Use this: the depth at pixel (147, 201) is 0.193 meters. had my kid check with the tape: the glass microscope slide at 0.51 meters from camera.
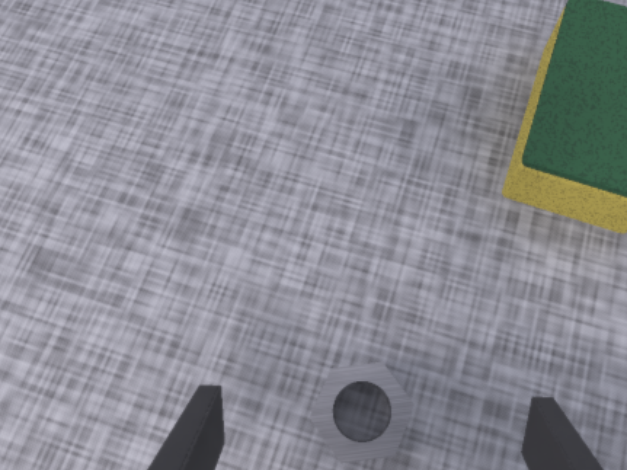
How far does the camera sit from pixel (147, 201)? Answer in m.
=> 0.193 meters
